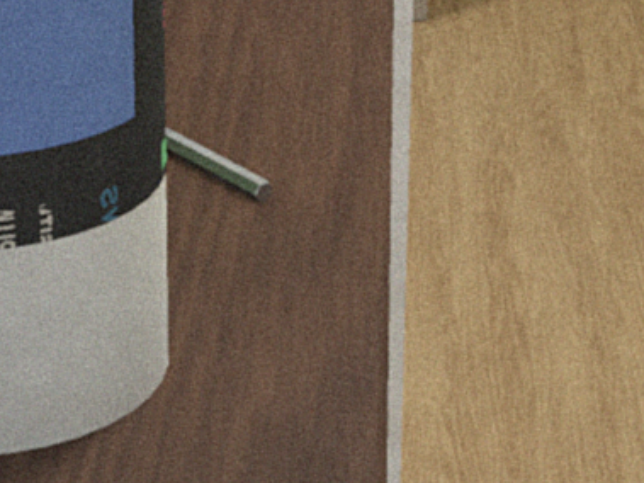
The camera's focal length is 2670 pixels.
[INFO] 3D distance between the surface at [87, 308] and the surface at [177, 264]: 8 cm
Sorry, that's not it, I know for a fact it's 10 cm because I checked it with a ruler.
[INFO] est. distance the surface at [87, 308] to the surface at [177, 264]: 10 cm
